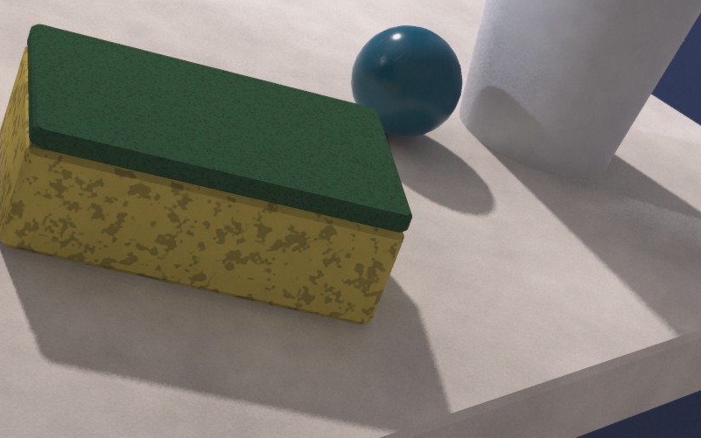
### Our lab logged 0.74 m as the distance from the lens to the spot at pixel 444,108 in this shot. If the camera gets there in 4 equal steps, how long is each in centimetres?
18.5 cm

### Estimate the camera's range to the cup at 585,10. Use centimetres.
approx. 73.6 cm

